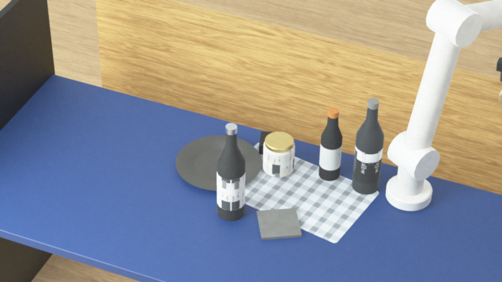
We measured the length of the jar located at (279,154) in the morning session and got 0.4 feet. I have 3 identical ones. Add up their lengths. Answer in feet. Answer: 1.2
